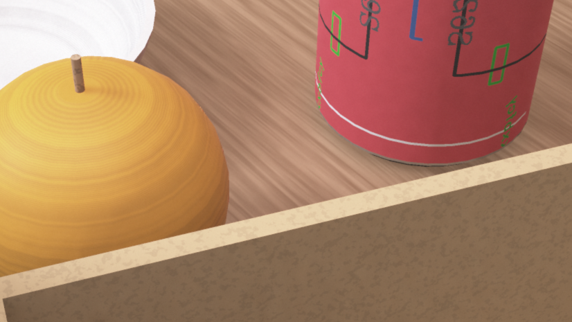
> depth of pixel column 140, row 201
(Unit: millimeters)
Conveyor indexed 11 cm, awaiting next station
256
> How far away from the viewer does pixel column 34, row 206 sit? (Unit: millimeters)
253
